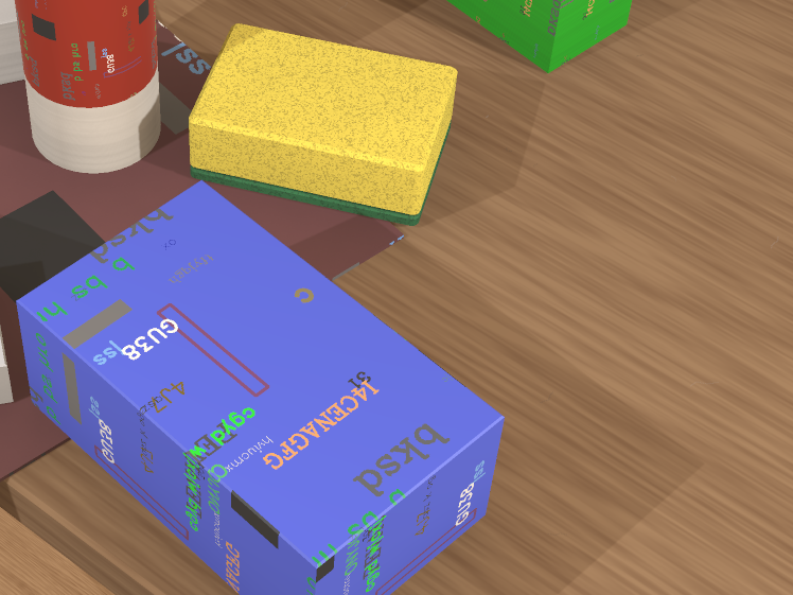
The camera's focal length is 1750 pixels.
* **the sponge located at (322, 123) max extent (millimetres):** 110
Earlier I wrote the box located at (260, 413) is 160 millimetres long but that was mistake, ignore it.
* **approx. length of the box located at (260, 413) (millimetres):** 176
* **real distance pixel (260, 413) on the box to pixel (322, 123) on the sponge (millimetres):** 185
